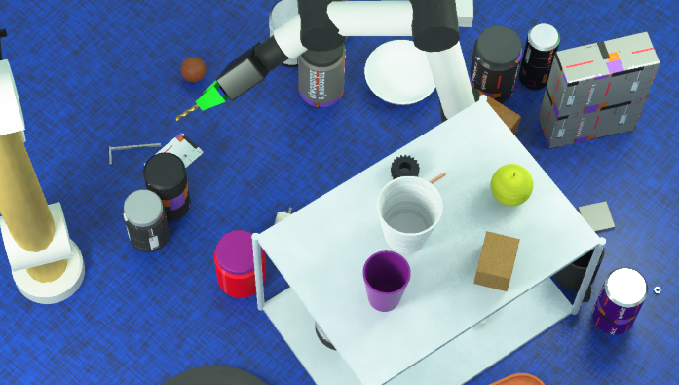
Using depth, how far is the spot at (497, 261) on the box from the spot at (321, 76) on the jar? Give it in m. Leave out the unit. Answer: 0.53
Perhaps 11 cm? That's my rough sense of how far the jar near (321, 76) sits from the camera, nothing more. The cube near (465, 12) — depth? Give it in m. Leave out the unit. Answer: 2.71
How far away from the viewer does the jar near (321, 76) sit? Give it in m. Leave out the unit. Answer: 2.56
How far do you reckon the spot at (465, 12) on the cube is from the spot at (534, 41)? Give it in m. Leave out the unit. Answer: 0.18
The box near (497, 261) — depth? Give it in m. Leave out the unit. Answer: 2.2
